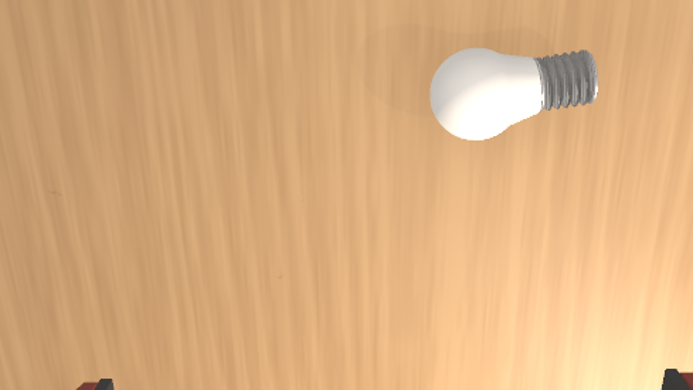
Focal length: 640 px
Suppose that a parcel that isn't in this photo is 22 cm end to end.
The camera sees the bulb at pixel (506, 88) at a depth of 27.6 cm.
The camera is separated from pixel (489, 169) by 33.1 cm.
